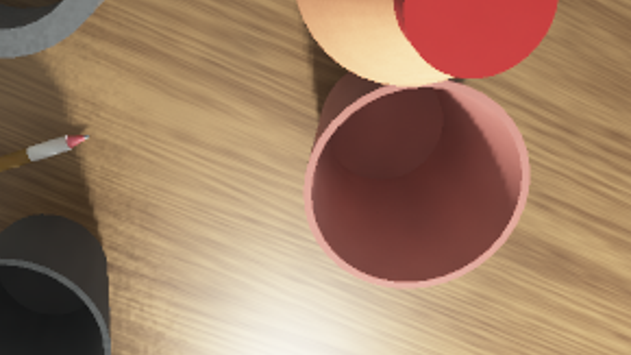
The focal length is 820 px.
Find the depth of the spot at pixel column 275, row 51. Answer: 38.6 centimetres.
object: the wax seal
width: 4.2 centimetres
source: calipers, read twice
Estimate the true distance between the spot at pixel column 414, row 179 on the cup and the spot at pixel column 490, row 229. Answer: 6.9 centimetres.
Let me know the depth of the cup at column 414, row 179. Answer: 40.2 centimetres.
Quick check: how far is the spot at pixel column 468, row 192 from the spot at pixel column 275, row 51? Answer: 10.9 centimetres.
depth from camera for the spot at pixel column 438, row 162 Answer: 39.7 centimetres.
